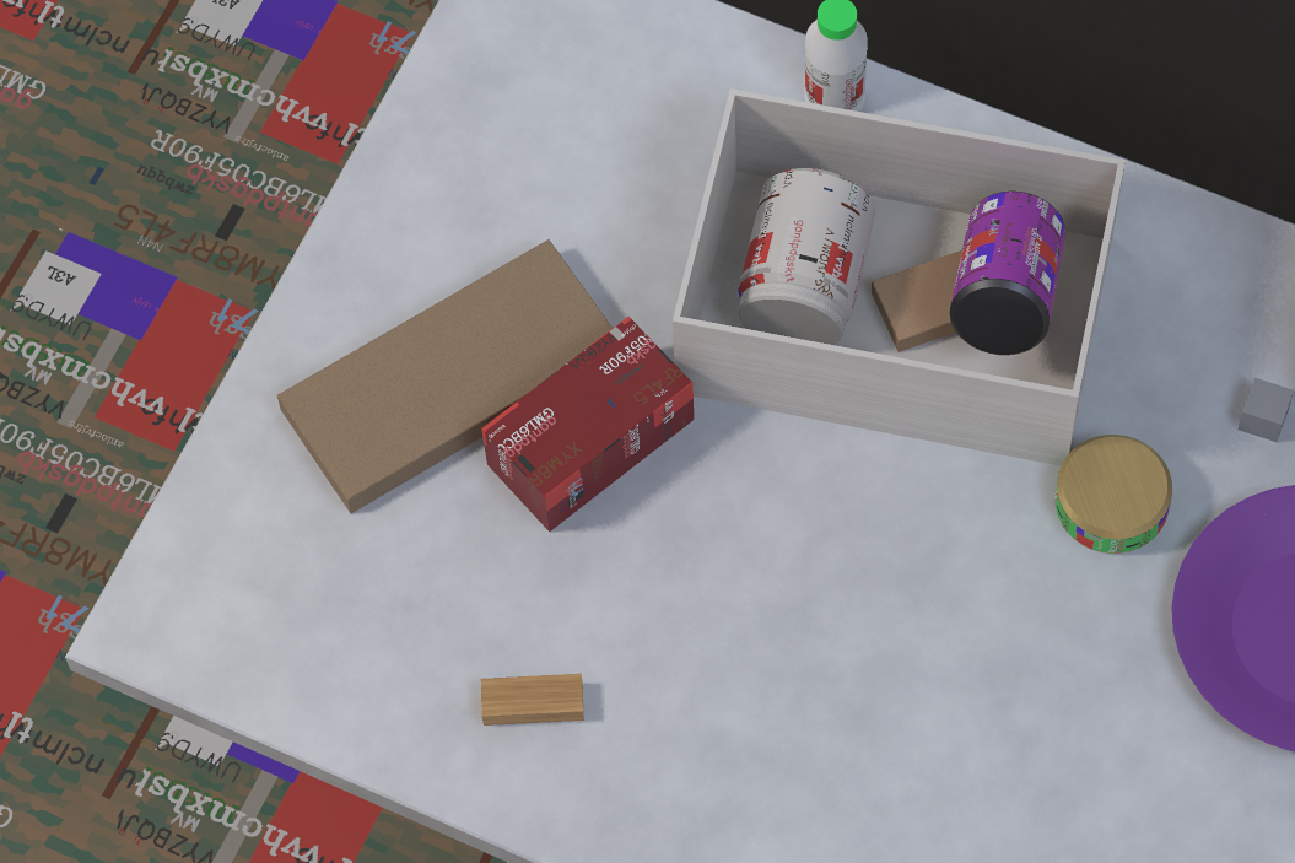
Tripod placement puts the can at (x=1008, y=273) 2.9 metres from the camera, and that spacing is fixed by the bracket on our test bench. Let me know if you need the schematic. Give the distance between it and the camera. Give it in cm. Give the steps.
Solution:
Depth ≈ 290.0 cm (given)
No estimate is needed, so the answer is 290.0 cm.
